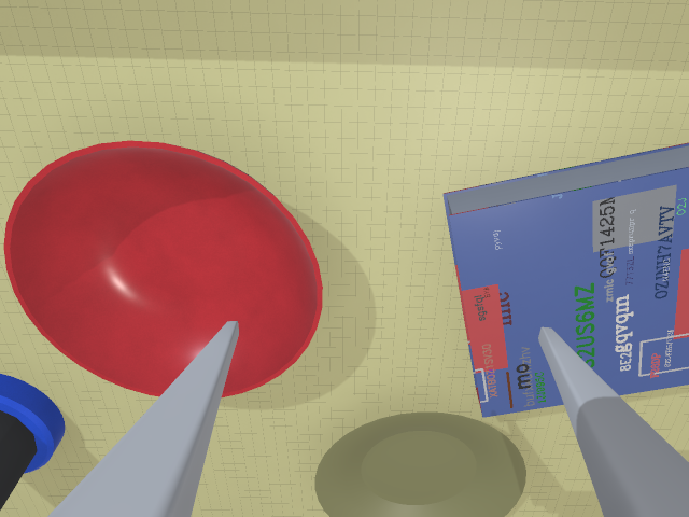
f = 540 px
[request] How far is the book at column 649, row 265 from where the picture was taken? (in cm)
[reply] Measured from the camera, the book at column 649, row 265 is 29.4 cm away.
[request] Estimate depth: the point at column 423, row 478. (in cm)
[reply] The camera sees the point at column 423, row 478 at a depth of 43.4 cm.
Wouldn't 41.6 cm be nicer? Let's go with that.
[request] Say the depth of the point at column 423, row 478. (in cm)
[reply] Along the camera's viewing axis, the point at column 423, row 478 is 43.4 cm out.
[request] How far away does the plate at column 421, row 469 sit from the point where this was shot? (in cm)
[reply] Relative to the camera, the plate at column 421, row 469 sits at a depth of 42.8 cm.
